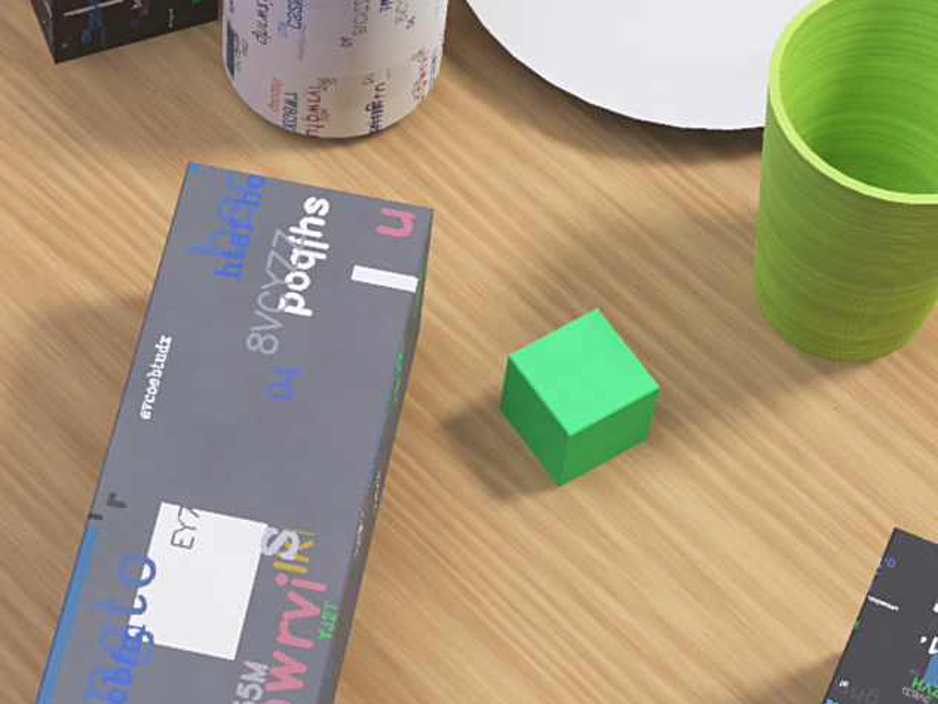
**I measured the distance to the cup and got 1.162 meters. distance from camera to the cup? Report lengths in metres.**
1.162 meters

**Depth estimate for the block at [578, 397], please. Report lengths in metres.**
1.122 meters

